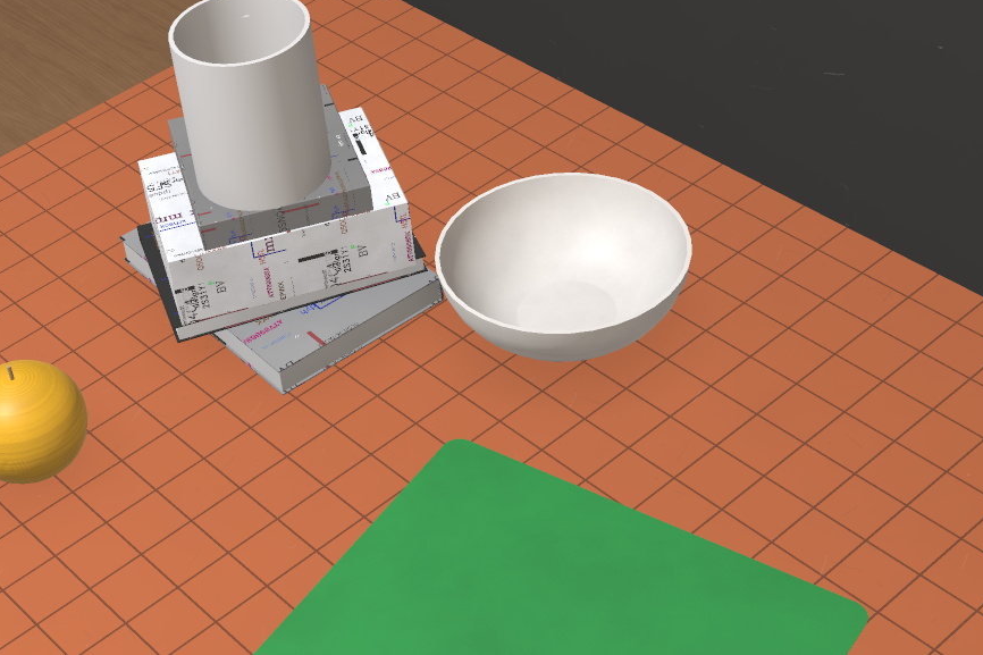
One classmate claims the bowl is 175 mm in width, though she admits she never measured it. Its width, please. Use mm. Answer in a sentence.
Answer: I'd put it at 161 mm.
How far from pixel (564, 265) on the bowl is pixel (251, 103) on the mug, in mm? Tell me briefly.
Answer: Approximately 261 mm.
